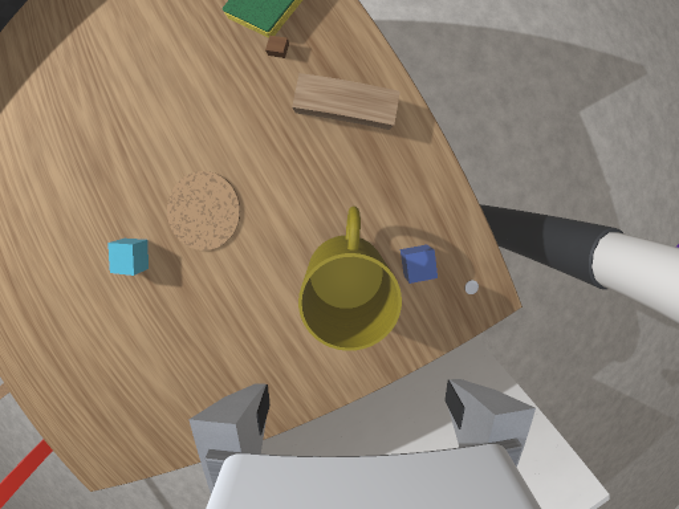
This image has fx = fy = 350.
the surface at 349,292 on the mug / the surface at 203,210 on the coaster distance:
19.8 cm
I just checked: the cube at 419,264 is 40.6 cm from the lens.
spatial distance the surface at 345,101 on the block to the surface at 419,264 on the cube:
20.8 cm
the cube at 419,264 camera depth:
40.6 cm
